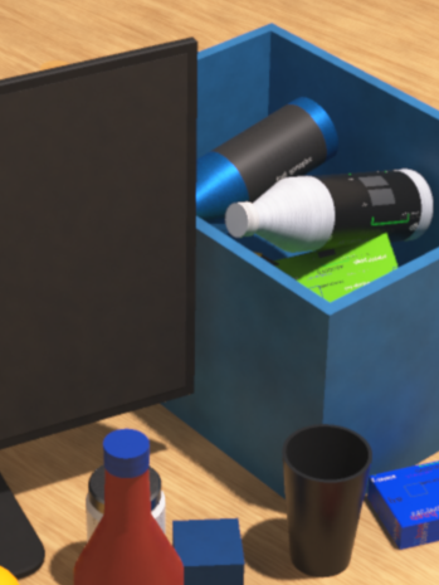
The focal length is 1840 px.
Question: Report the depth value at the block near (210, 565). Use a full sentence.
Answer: The block near (210, 565) sits 1.46 metres from the camera.

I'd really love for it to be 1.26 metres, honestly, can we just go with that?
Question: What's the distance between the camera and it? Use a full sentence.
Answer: The z-distance from the camera to the block near (210, 565) is 1.46 metres.

